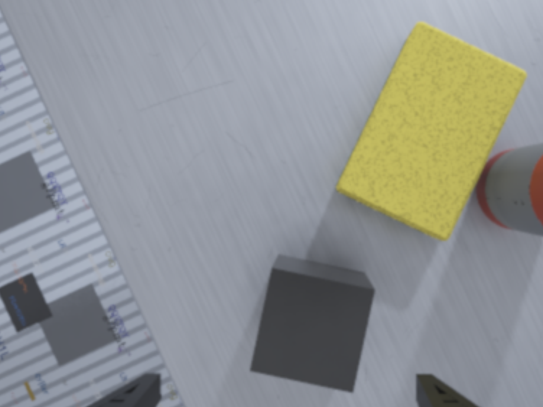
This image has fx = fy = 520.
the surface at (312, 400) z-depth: 27.2 cm
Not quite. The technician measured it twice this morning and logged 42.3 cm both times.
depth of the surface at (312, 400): 42.3 cm
